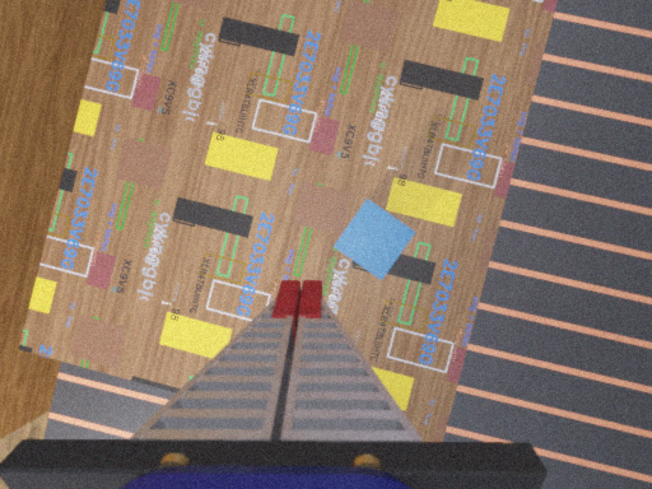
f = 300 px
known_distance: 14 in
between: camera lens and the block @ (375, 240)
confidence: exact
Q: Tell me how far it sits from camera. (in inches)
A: From what you told me, 14 in.
